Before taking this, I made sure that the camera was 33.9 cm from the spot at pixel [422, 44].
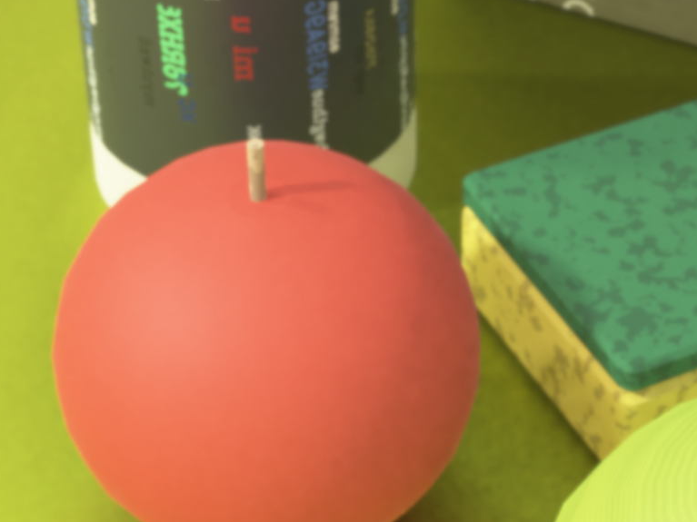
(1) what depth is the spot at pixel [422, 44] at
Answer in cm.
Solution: 33.9
